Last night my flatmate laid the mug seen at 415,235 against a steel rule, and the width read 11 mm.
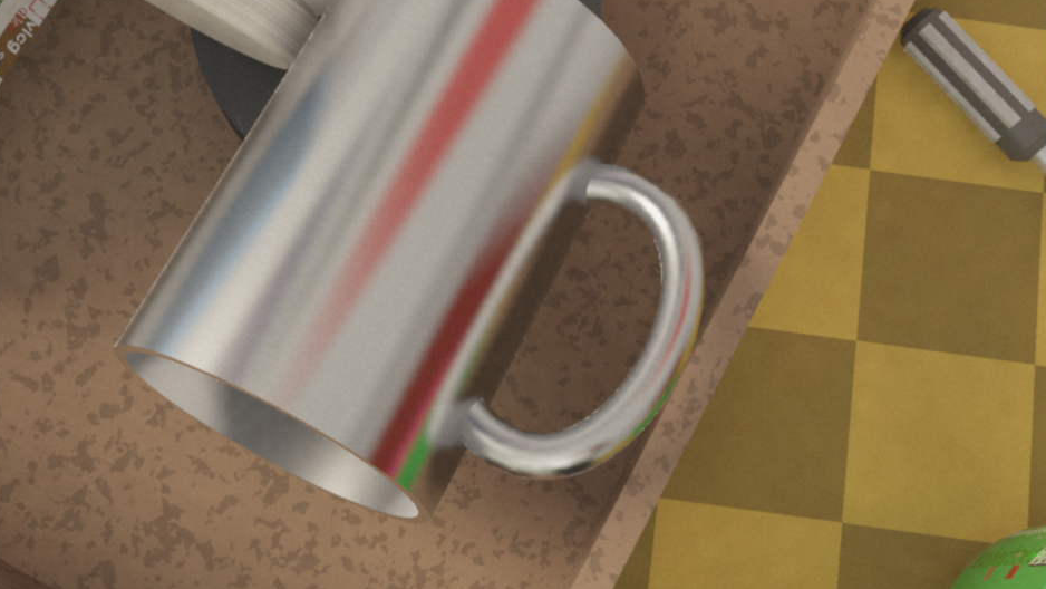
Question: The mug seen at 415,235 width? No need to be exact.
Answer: I think there's been a mix-up: it looks like 11 cm, not 11 mm.

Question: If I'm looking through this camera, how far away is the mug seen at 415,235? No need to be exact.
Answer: Depth: 31 cm.

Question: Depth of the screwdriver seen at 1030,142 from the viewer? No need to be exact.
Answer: About 42 cm from the camera.

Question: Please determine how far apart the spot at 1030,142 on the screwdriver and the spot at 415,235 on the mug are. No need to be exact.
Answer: They're about 20 cm apart.

